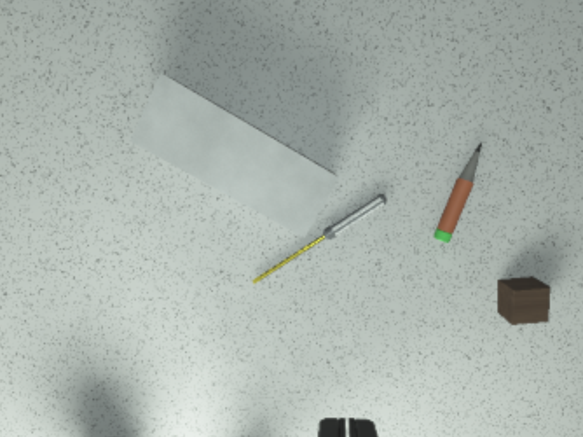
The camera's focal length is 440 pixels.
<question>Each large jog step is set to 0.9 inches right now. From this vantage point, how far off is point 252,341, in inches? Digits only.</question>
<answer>17.3</answer>
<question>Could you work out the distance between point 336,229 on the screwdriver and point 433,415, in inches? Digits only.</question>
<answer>9.3</answer>
